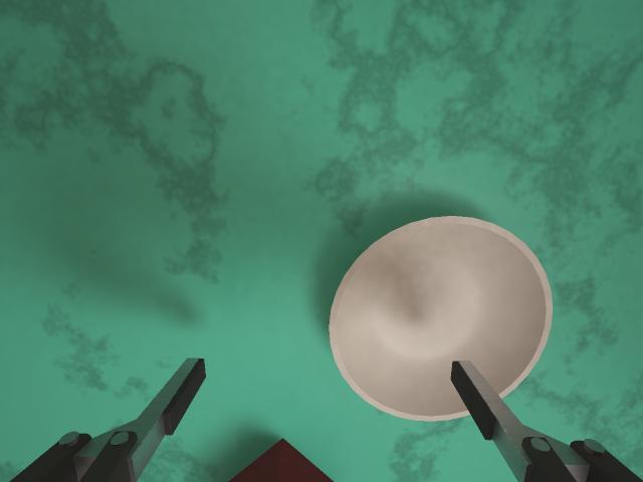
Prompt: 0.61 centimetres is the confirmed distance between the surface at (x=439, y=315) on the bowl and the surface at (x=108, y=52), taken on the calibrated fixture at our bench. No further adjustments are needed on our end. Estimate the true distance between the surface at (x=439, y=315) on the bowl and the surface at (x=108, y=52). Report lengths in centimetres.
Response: Roughly 19.3 centimetres. The 0.61 centimetres figure must have the wrong number or unit.

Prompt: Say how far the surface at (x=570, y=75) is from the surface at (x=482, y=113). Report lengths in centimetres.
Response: I'd say 4.1 centimetres.

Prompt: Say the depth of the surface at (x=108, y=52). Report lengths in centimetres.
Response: About 13.2 centimetres from the camera.

